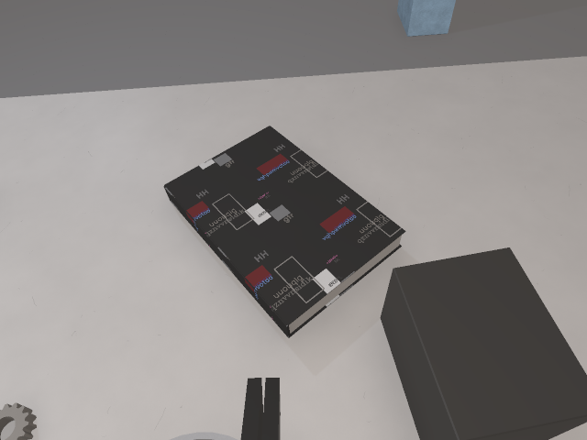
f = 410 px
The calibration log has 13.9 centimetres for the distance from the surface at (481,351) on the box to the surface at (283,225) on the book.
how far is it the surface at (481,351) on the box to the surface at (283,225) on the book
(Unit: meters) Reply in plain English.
0.139 m
